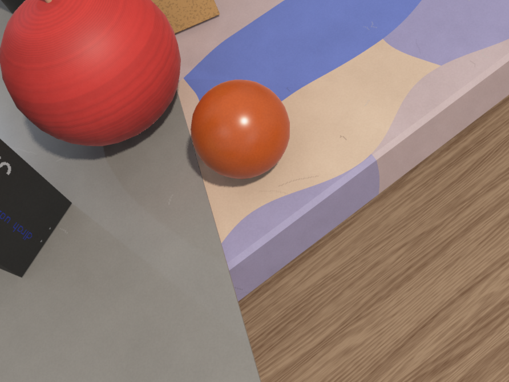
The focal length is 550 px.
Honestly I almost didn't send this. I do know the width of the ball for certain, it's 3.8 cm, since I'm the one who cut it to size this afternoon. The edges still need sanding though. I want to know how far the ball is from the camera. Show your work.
Actual size = 3.8 cm (your figure)
Opposite edges: (190, 129), (289, 129)
Size in pixels = 289 − 190 = 99 px
Distance = focal length × actual size / size in pixels = 550 × 3.8 / 99 = 21.1 cm
